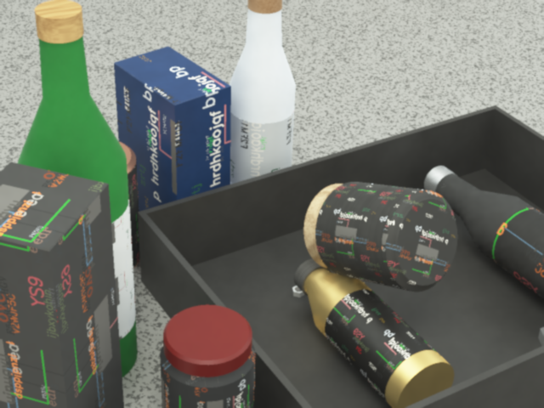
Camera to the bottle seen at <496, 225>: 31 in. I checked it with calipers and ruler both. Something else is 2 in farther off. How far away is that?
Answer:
33 in.
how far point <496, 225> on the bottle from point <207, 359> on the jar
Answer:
12 in.
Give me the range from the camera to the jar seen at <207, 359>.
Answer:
23 in.
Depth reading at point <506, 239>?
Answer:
31 in.
